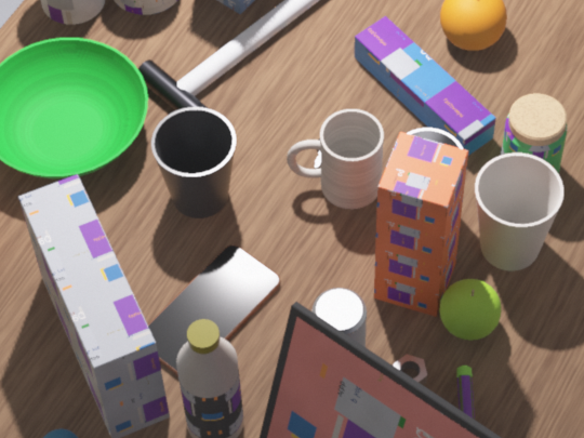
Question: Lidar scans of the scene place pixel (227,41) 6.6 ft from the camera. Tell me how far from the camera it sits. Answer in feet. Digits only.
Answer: 6.6

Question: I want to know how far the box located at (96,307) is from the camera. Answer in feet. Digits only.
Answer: 5.4

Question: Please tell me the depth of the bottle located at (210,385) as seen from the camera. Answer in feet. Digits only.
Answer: 5.3

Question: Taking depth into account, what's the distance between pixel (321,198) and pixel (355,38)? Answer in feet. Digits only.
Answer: 0.7

